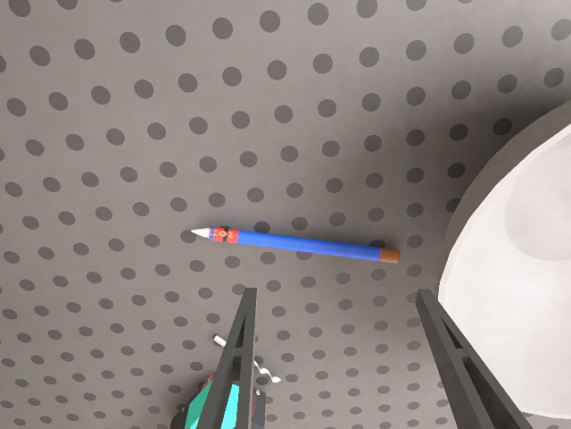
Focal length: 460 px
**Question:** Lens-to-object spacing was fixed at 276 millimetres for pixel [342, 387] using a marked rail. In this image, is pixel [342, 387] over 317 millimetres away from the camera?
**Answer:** No

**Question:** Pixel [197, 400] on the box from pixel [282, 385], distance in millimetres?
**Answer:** 50 millimetres

